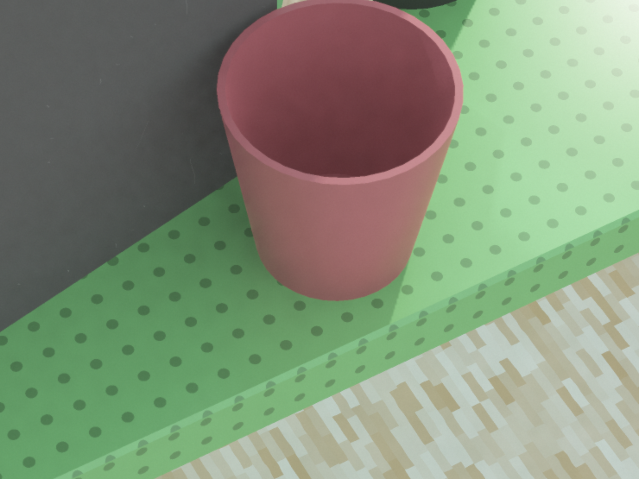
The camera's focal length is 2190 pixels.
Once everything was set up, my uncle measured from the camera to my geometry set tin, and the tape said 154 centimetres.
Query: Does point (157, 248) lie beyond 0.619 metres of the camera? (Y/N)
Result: Y
